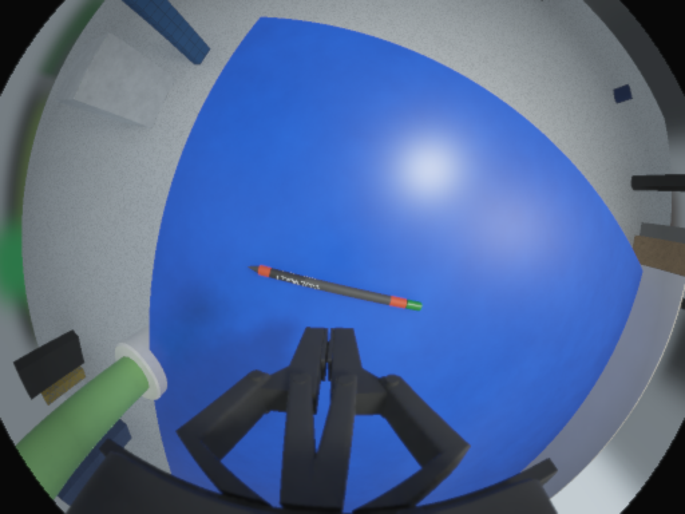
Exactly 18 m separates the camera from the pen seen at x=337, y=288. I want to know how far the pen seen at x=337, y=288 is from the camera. 18 m can't be right. It looks like about 18.2 cm.
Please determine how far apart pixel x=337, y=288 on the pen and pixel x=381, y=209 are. 7.1 cm
